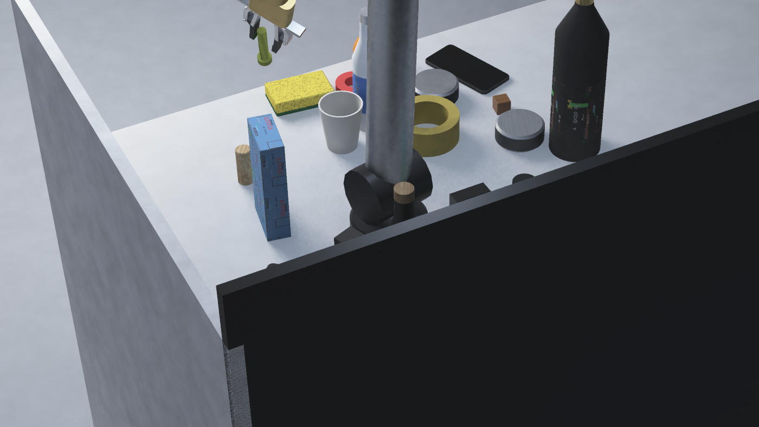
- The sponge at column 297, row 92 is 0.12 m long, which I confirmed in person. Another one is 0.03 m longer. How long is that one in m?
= 0.15
